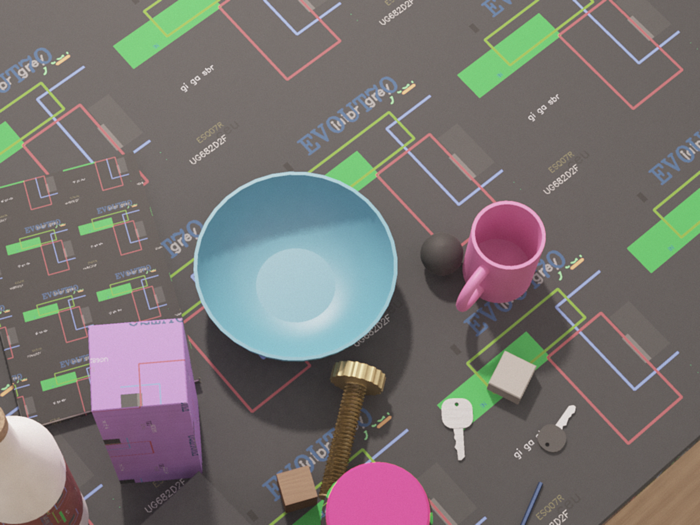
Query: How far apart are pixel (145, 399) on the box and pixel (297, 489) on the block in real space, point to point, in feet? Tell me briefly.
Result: roughly 0.7 feet
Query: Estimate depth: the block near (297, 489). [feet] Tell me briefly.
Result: About 4.6 feet.
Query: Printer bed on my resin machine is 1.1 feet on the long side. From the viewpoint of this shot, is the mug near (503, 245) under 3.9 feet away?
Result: No.
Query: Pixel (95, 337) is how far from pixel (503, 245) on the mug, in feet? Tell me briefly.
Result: Around 1.4 feet.
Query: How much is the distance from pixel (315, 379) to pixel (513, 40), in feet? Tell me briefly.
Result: They're about 1.3 feet apart.
